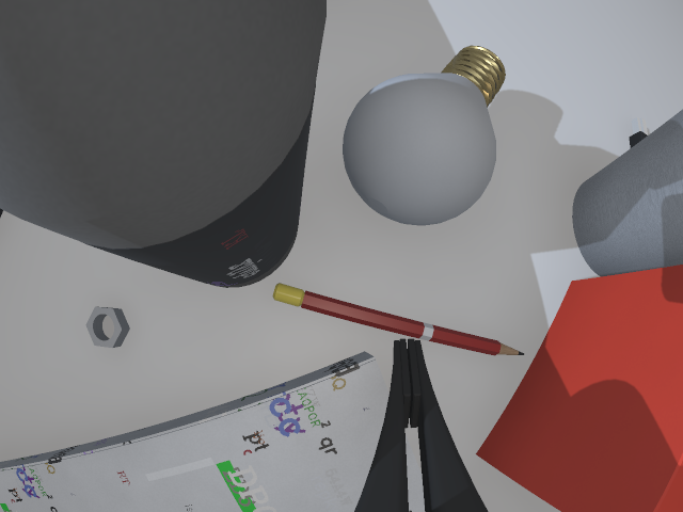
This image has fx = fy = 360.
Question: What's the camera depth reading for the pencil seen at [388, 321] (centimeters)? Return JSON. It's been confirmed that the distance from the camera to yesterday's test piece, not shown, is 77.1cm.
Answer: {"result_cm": 14.2}

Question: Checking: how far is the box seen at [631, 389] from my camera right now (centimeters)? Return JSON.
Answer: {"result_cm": 8.9}

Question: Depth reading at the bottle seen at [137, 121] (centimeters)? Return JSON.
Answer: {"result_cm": 2.5}

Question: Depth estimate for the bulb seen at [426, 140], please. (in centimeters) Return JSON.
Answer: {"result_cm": 10.2}

